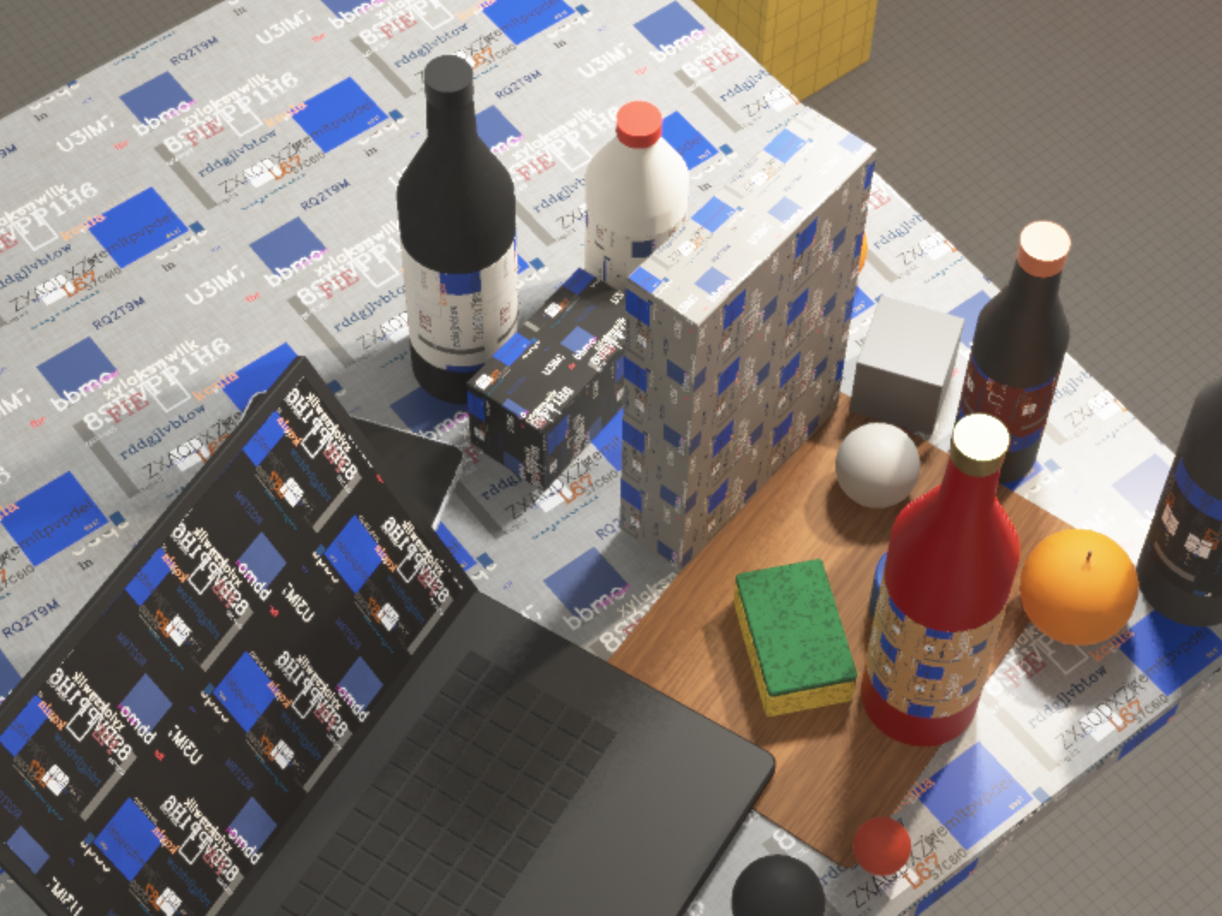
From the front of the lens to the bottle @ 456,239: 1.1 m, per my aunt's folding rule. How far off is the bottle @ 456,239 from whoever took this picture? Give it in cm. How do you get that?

Depth ~ 110.0 cm (from the question)
Answer: 110.0 cm
